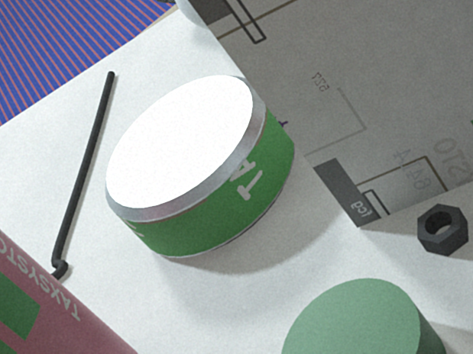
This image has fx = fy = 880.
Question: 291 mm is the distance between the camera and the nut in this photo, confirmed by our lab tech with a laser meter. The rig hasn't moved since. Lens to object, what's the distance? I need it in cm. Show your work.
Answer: Distance: about 29.1 cm (as stated)
So the depth is 29.1 cm.
